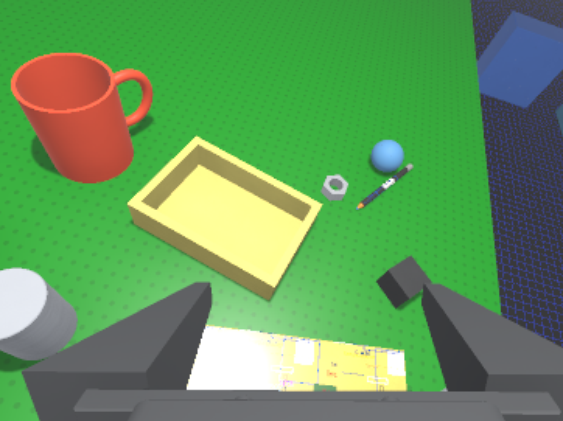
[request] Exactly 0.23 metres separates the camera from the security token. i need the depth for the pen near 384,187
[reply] 0.42 metres
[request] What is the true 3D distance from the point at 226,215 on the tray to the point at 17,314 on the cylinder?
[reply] 0.178 metres
